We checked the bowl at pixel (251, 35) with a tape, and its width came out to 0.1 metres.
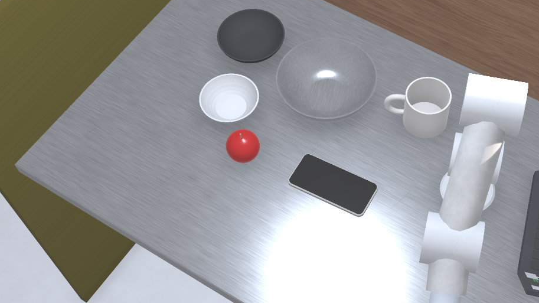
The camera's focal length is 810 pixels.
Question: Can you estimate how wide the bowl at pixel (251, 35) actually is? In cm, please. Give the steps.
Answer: True span ≈ 10.0 cm, as given
There's nothing to calculate: the width is 10.0 cm.
